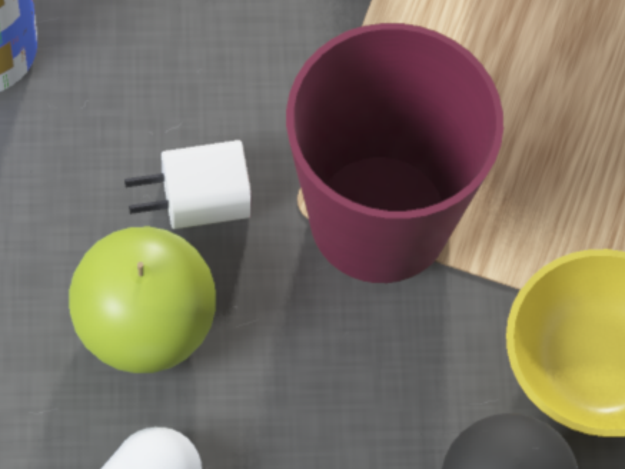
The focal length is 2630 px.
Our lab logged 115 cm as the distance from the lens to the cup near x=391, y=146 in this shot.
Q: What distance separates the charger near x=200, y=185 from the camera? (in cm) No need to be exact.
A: approx. 113 cm
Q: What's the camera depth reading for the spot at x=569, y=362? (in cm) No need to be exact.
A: approx. 112 cm
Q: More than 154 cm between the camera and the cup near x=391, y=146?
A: no
